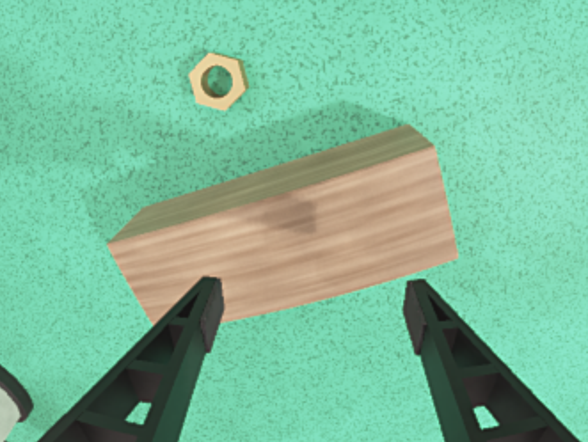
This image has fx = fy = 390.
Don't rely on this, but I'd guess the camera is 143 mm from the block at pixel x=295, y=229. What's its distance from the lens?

171 mm

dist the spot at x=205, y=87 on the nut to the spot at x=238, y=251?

83 mm

